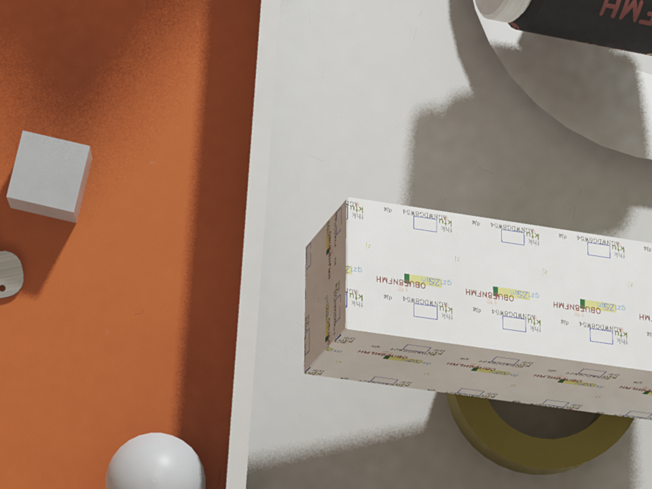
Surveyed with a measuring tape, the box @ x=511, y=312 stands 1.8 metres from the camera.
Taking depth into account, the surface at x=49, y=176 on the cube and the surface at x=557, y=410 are 0.37 metres apart.
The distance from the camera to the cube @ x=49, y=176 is 1.93 metres.
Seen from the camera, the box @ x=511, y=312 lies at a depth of 1.8 metres.
